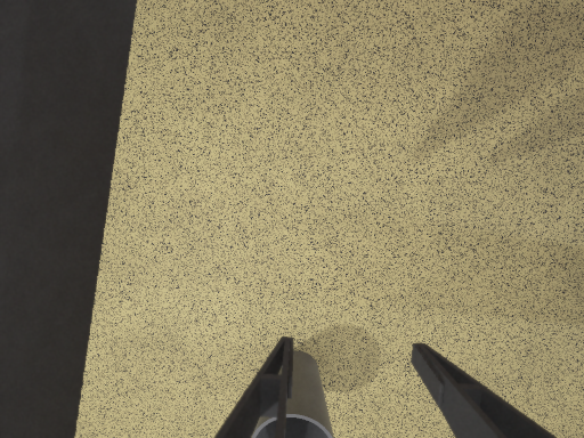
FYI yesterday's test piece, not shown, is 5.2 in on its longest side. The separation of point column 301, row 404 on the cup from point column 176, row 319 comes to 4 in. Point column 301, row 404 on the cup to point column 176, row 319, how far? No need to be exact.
4 in
